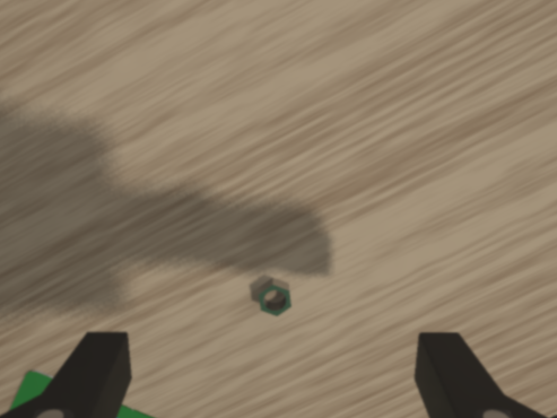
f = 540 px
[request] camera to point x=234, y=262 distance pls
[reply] 16.8 centimeters
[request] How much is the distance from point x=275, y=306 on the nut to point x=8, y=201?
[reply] 8.6 centimeters
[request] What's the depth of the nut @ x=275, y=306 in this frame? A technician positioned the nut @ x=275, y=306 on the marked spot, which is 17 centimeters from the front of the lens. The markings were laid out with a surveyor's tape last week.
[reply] 17 centimeters
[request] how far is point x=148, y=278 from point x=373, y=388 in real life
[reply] 8.4 centimeters
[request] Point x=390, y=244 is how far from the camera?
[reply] 16.7 centimeters
